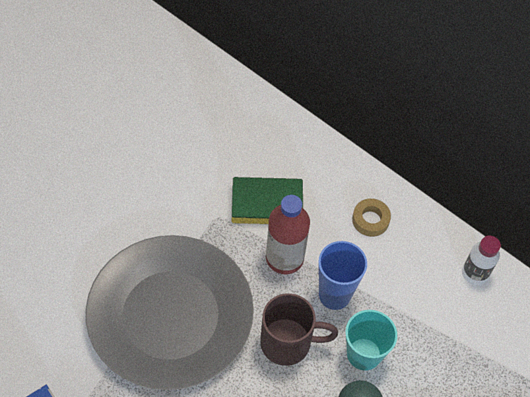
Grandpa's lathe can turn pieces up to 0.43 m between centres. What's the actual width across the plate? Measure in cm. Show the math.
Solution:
Depth ≈ 141.6 cm
Edges: (86, 312), (253, 312)
Span in the image = 253 − 86 = 167 px
Focal length ≈ 940 px
Actual span = depth × span in the image ÷ focal length = 141.6 × 167 ÷ 940 = 25.2 cm
